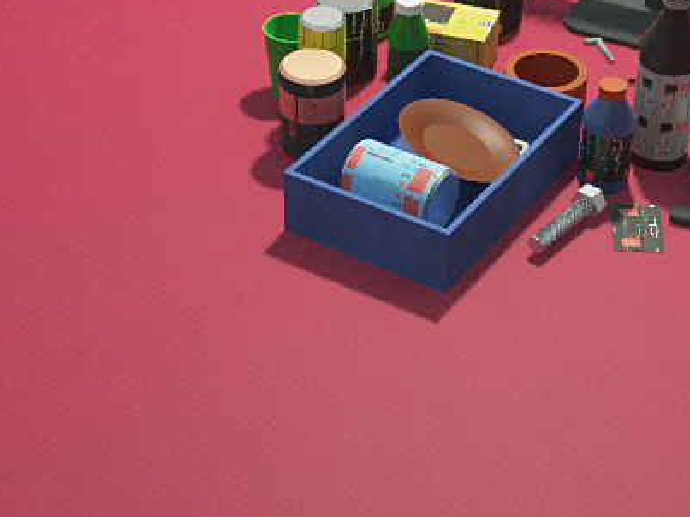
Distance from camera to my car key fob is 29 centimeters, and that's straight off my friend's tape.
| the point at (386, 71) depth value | 234 centimeters. |
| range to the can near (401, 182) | 203 centimeters. |
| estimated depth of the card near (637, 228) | 209 centimeters. |
